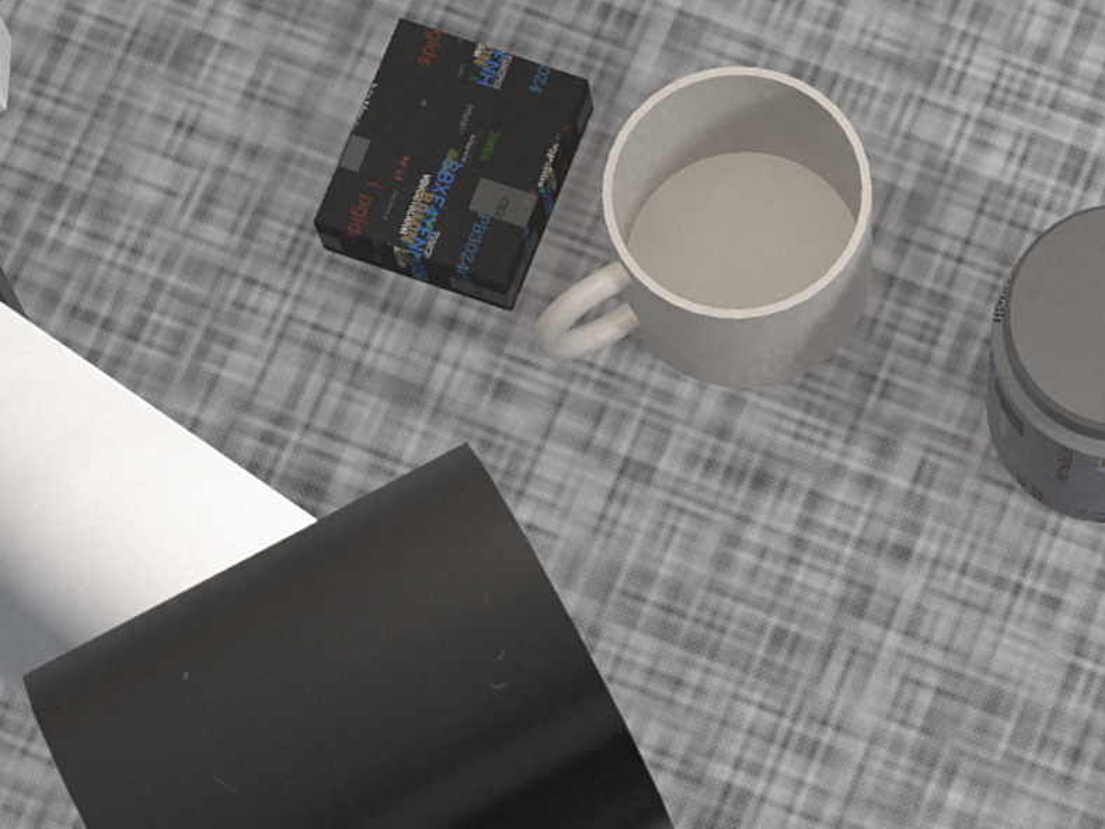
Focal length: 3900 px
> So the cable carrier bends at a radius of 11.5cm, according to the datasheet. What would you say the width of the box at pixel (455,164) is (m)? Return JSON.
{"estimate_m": 0.07}
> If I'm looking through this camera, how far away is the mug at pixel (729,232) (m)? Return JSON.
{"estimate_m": 1.38}
